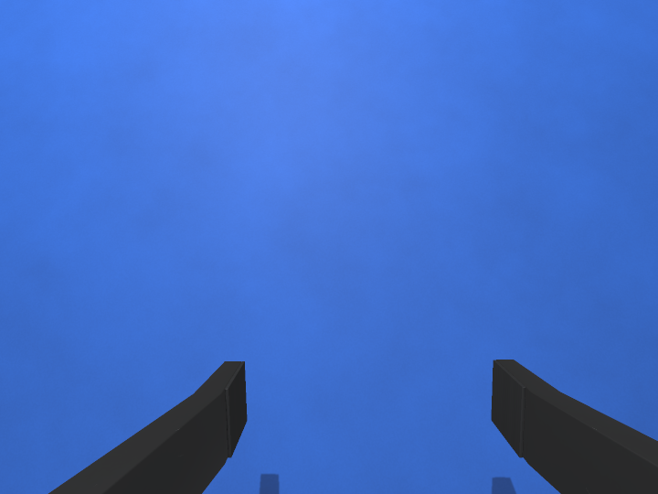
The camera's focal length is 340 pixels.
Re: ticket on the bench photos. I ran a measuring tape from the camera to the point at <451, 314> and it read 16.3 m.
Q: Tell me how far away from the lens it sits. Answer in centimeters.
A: Roughly 16.3 cm. The 16.3 m figure must have the wrong number or unit.
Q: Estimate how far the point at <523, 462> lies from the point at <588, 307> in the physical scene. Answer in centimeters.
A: 7.7 cm.
